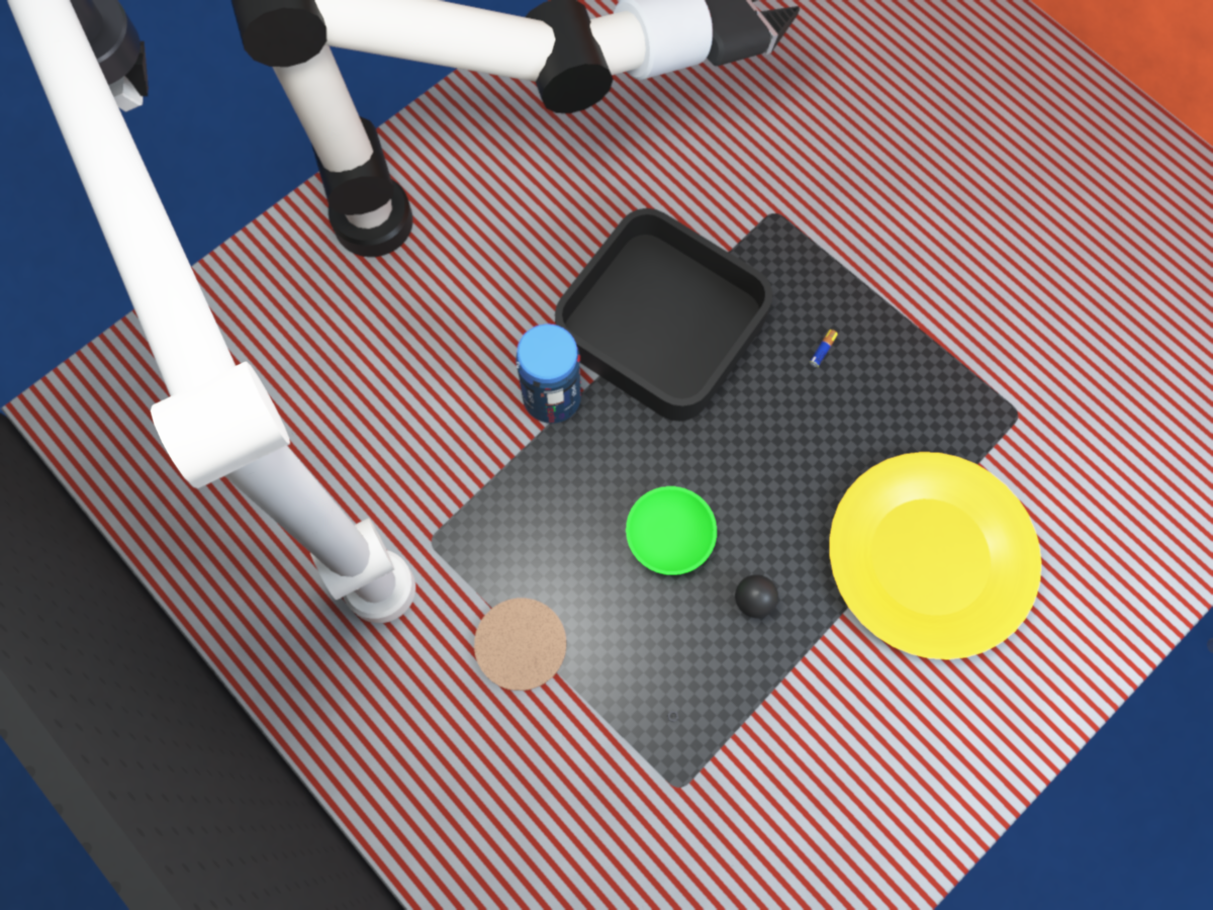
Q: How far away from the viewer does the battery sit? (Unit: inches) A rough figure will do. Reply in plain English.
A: That's 47 inches.
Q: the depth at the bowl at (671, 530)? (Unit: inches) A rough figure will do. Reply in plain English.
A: I'd say 45 inches.
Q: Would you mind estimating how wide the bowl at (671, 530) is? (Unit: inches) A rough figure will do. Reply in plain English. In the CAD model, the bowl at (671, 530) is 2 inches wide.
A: From what you told me, 2 inches.
